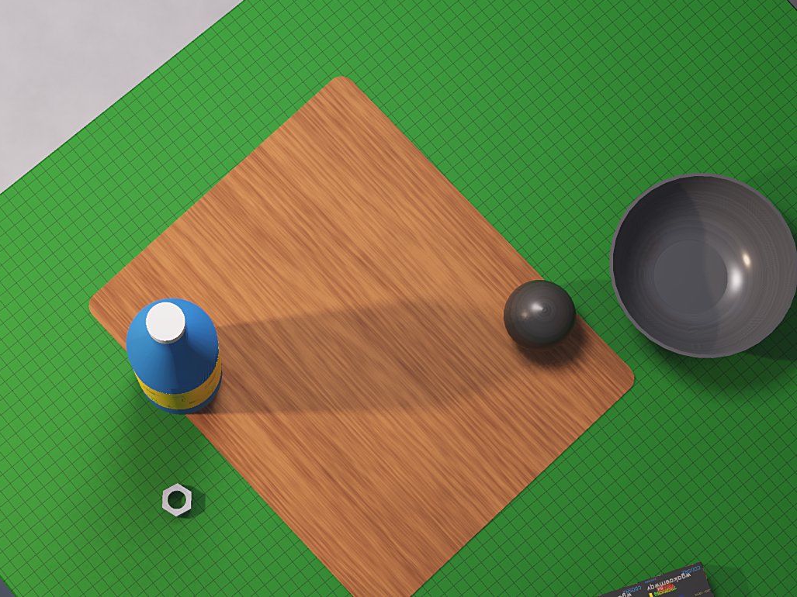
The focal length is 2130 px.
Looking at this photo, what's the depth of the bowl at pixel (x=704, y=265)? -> approx. 1.96m
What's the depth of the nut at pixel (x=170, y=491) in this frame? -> approx. 1.91m
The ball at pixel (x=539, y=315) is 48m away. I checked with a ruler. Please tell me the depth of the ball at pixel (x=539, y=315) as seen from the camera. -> It looks closer to 1.89m, so I'd double-check that 48m.
